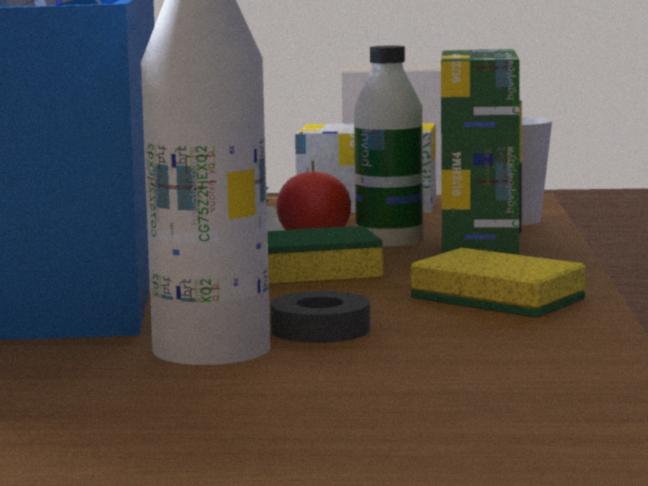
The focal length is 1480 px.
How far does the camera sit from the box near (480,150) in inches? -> 44.6 inches.
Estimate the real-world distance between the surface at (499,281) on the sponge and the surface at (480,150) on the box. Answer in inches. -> 5.7 inches.
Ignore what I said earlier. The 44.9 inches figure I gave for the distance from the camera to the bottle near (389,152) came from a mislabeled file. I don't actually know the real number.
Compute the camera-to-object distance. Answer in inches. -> 49.2 inches.
